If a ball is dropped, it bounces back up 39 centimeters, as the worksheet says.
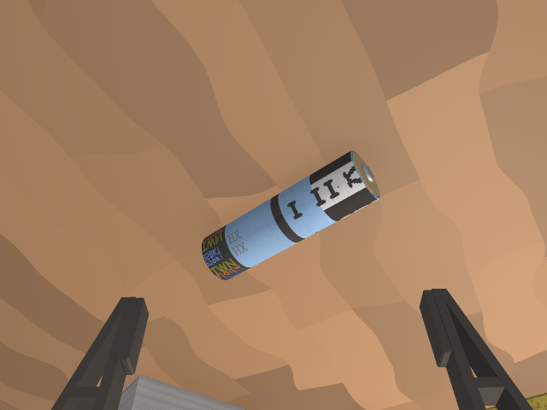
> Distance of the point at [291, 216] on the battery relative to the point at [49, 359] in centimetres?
16.2
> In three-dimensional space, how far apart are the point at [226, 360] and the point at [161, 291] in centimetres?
5.9
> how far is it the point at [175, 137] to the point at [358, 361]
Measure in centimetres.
15.5
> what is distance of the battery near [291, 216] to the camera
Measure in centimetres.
15.9
